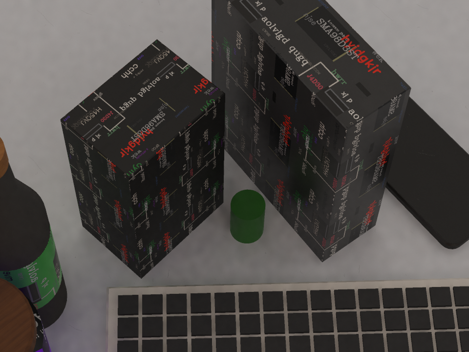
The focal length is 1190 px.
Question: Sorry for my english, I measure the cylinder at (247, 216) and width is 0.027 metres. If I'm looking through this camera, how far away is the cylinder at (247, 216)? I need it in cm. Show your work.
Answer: Actual span ≈ 2.7 cm (your figure)
Edge pixels: (230, 215), (264, 217)
Span in the image = √((264 - 230)² + (217 - 215)²) = 34 px
Depth = focal length · actual span / span in the image = 1190 · 2.7 / 34 = 94.5 cm
